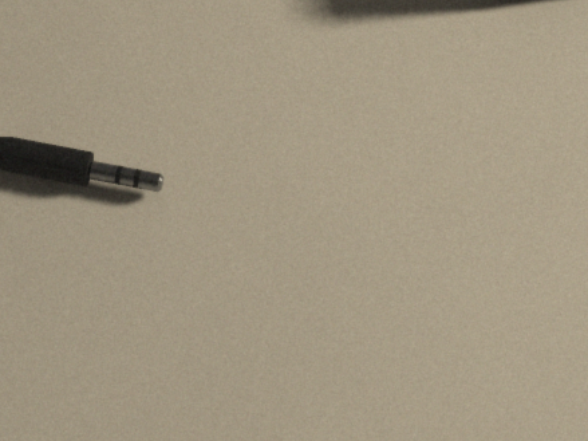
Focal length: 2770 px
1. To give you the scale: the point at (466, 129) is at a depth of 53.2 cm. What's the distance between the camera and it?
53.2 cm.
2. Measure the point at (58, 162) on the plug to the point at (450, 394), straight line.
Around 8.5 cm.
